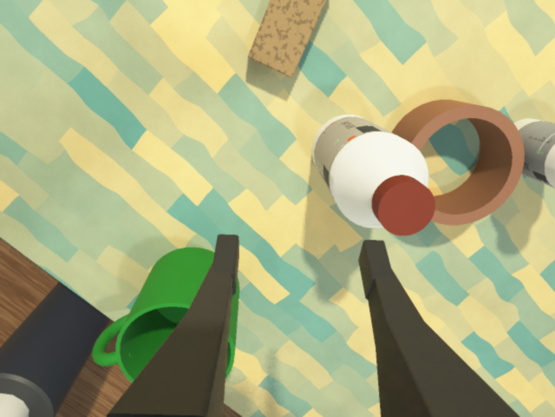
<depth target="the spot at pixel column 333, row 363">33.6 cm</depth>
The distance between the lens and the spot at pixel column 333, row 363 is 33.6 cm.
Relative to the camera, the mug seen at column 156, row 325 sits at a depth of 29.5 cm.
